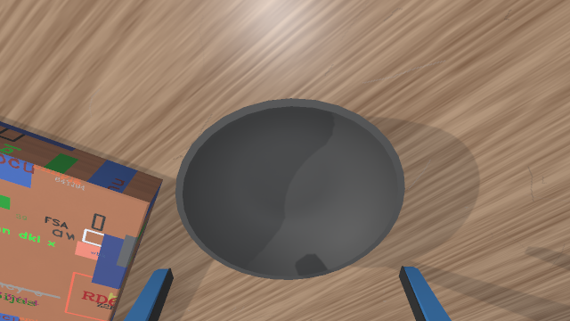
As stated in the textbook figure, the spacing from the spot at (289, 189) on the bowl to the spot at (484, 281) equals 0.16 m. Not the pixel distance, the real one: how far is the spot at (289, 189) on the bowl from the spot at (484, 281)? The answer is 0.16 m.
